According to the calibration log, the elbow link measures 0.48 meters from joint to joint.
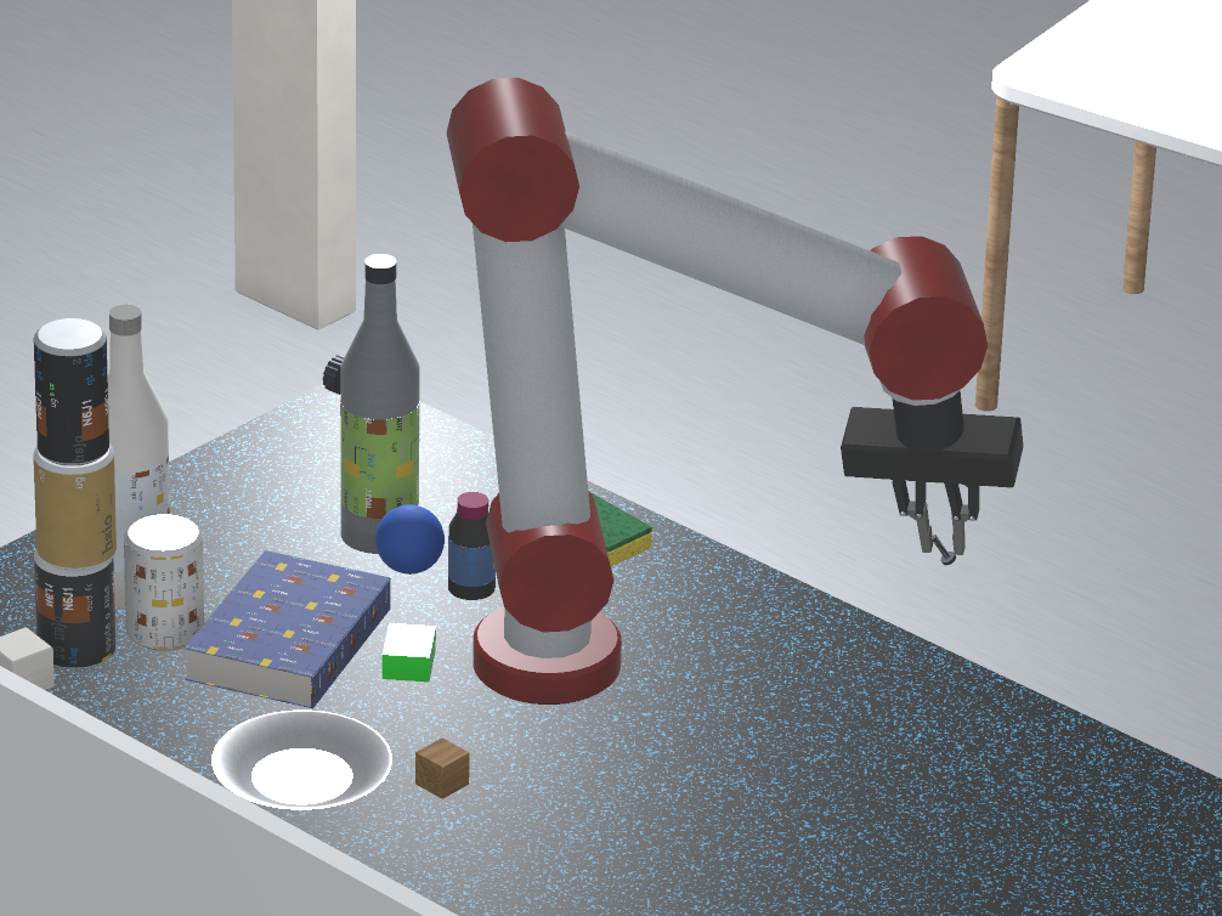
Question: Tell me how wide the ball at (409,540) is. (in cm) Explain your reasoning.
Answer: Depth ≈ 506.5 cm
Edge pixels: (375, 539), (443, 539)
Apparent size = 443 - 375 = 68 px
Focal length ≈ 5290 px
Real size = depth × apparent size / focal length = 506.5 × 68 / 5290 = 6.5 cm
